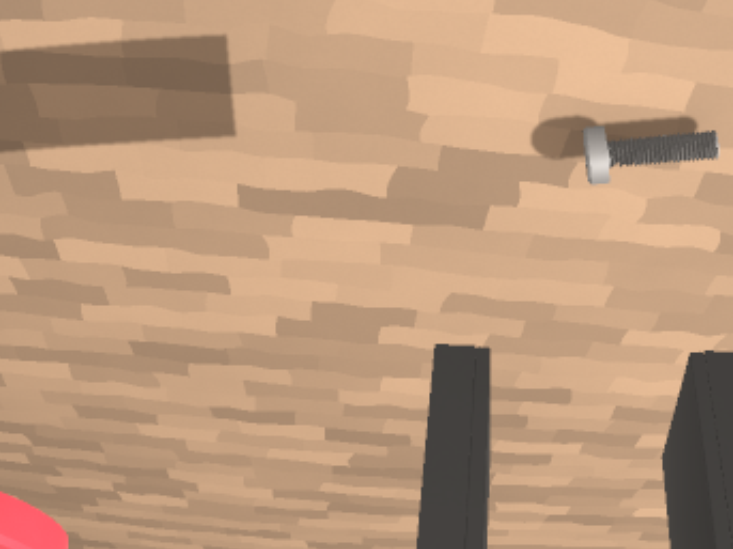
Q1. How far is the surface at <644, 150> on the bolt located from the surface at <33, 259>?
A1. 14.8 centimeters

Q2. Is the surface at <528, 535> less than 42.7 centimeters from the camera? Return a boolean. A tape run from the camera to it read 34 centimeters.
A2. true

